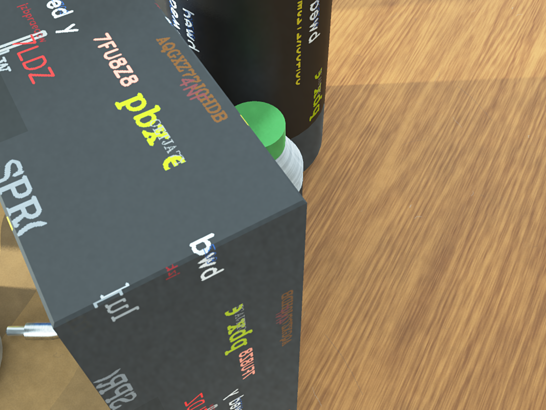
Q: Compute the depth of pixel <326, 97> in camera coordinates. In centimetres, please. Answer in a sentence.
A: The depth is 45 centimetres.
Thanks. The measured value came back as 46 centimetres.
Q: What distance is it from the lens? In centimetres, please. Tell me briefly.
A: 46 centimetres.
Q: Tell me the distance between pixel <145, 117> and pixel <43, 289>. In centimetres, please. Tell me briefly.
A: Straight line: 5.4 centimetres.
